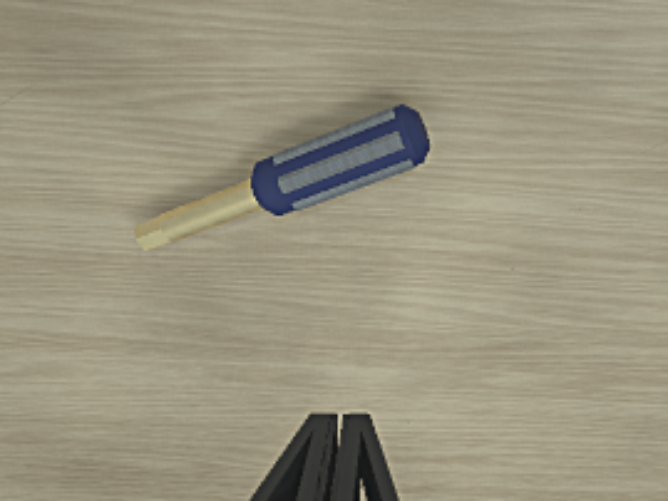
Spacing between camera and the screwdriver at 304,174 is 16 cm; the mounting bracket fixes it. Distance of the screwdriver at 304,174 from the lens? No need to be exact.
16 cm.

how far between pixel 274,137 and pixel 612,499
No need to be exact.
Around 19 cm.

